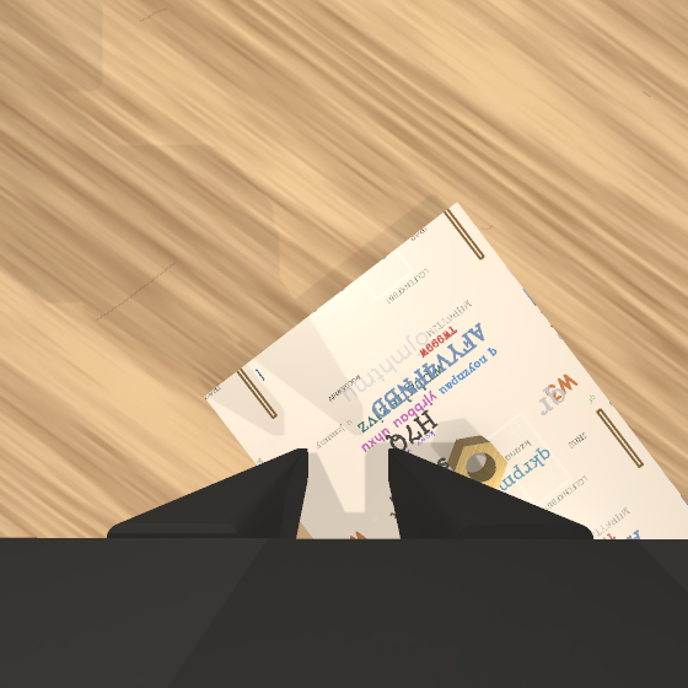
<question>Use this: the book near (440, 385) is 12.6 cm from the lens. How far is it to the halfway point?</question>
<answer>6.3 cm</answer>
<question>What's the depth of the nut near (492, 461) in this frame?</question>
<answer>12 cm</answer>
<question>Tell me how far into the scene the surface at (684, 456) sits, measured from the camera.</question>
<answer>13.5 cm</answer>
